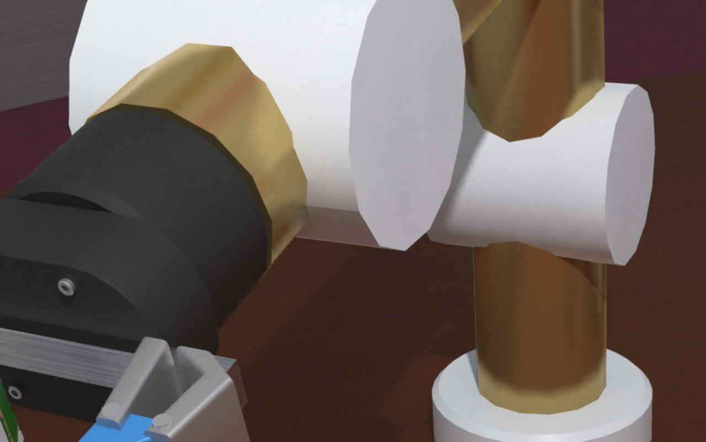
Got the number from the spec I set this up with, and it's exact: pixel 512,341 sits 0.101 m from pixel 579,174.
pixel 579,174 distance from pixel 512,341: 0.101 m
